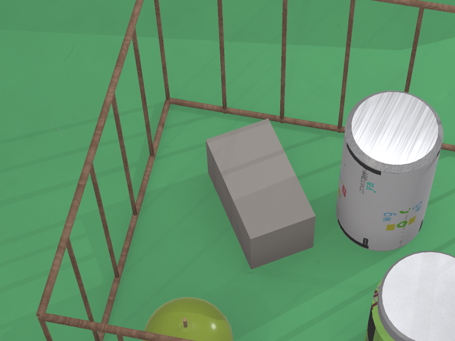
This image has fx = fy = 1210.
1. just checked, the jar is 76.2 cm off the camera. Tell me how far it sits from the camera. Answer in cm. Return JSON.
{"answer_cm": 76.2}
